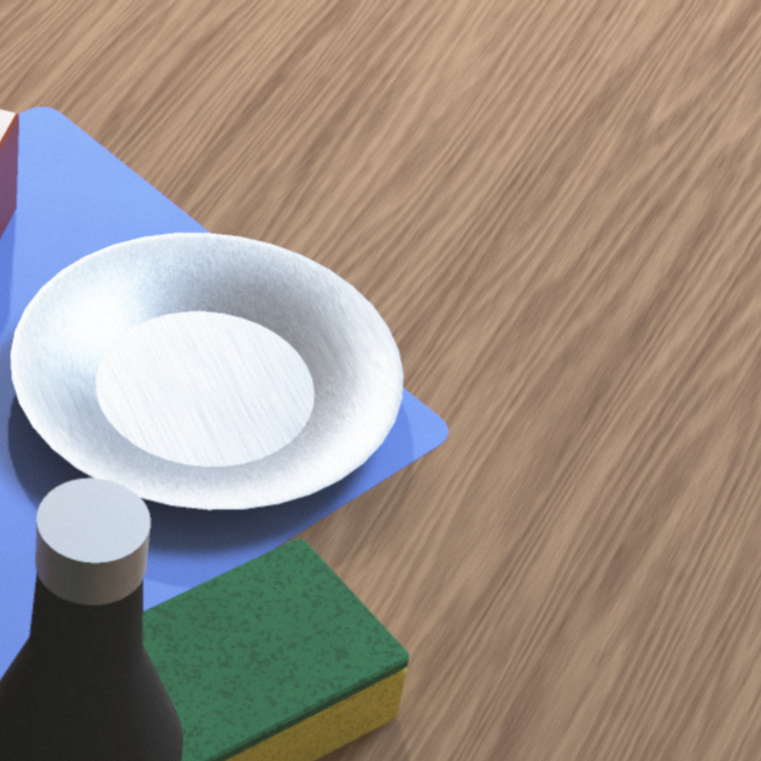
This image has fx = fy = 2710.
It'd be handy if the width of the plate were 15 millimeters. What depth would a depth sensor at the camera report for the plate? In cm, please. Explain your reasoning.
True span ≈ 15.3 cm
Edge pixels: (12, 370), (402, 370)
Apparent span = 402 - 12 = 390 px
Distance = focal length × true span / apparent span = 2710 × 15.3 / 390 = 106.3 cm
